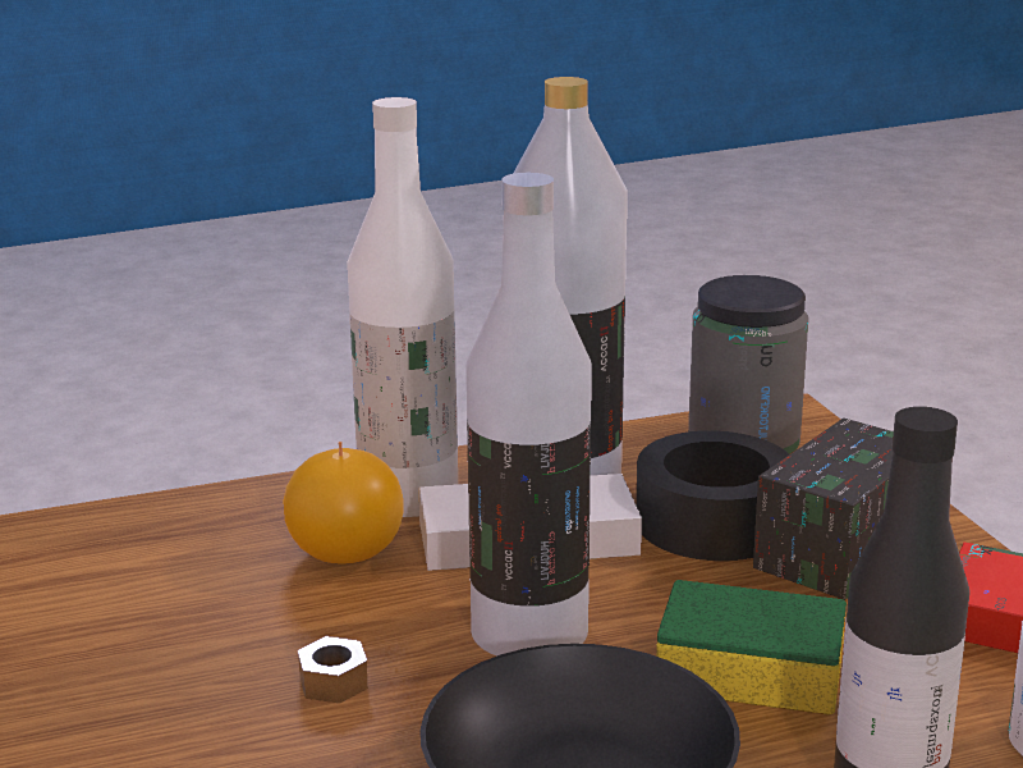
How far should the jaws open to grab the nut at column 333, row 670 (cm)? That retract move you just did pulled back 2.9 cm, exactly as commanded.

4 cm

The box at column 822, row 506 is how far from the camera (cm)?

106.8 cm

